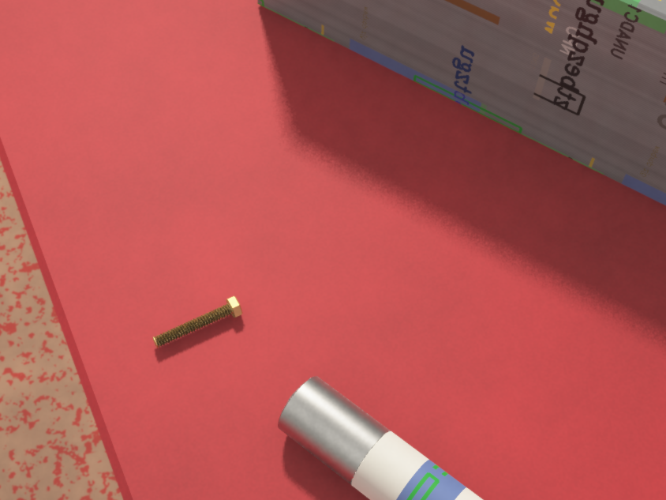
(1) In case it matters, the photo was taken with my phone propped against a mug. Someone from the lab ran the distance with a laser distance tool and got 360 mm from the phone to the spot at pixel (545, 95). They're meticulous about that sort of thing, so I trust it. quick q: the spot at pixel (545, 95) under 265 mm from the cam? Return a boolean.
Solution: False
